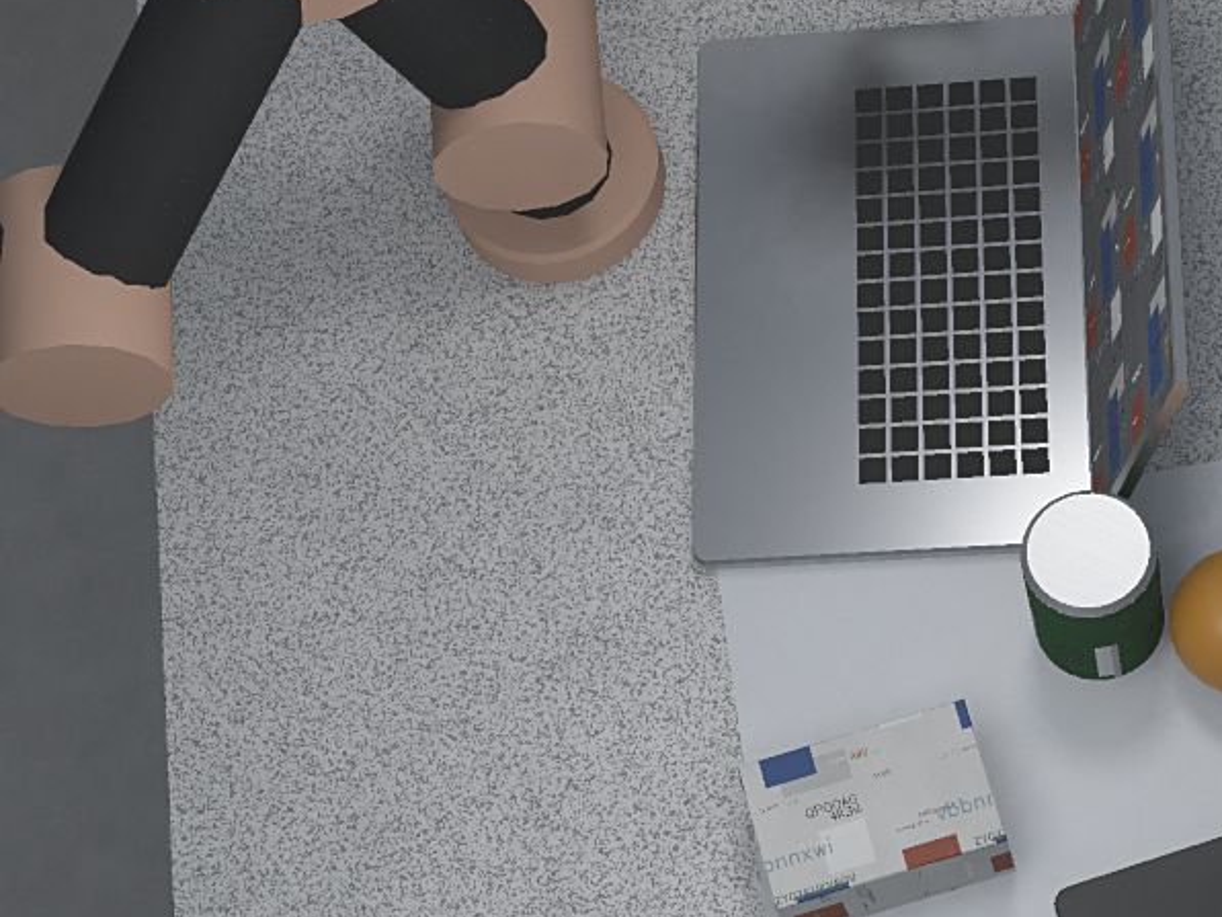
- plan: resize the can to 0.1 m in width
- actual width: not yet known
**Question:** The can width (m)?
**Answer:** Approximately 0.07 m

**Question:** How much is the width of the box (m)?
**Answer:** Approximately 0.13 m

